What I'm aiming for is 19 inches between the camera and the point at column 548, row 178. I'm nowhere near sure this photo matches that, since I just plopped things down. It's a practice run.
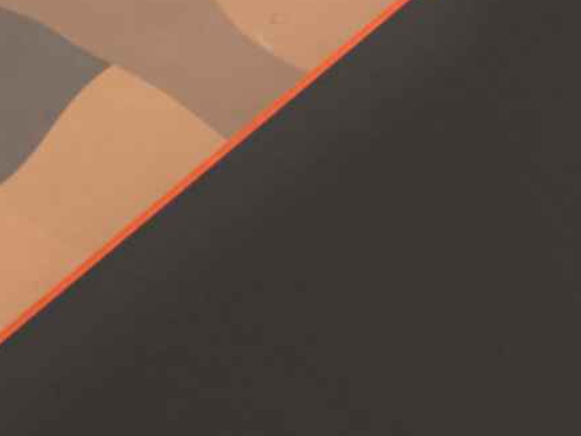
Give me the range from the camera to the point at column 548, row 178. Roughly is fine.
About 14 inches from the camera.
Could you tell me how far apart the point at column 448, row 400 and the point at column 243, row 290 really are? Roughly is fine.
roughly 1 inch
